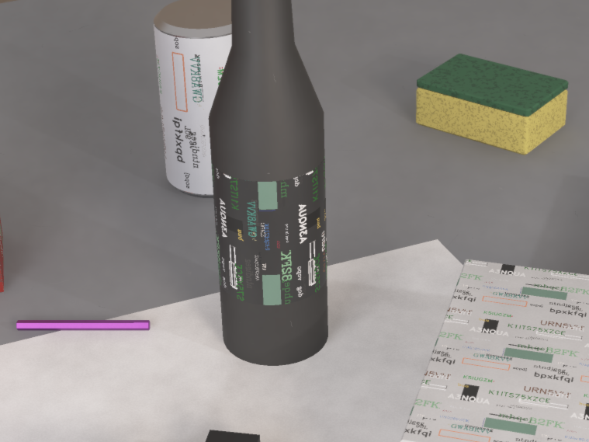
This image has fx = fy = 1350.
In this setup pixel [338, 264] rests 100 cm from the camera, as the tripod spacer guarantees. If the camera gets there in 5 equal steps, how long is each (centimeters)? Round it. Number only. 20
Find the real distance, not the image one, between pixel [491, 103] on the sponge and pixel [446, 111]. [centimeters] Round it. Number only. 5
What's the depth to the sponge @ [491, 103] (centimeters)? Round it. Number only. 114
